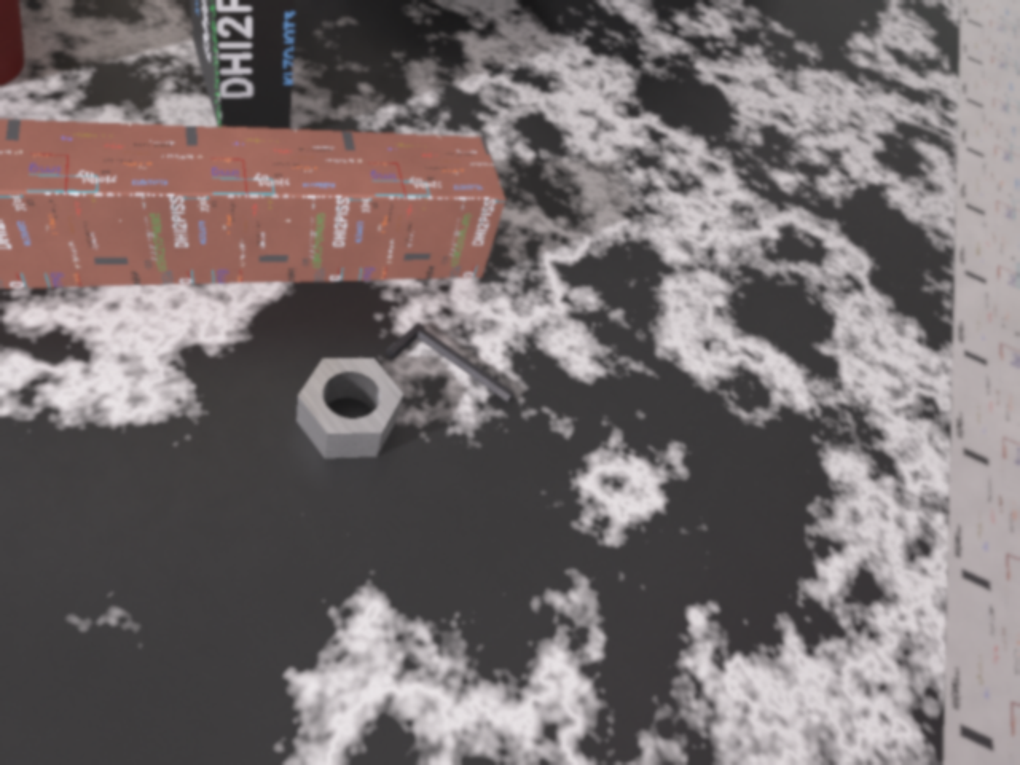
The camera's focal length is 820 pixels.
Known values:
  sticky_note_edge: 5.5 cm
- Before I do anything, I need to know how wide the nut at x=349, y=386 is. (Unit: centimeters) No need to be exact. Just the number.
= 3
